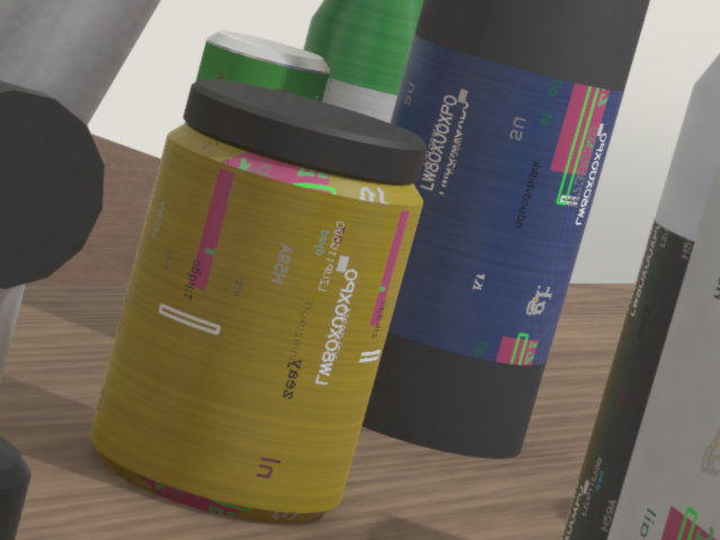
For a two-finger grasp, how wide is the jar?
roughly 87 millimeters
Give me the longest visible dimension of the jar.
roughly 147 millimeters
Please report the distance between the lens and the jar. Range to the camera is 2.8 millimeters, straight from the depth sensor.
Roughly 874 millimeters. The 2.8 millimeters figure must have the wrong number or unit.
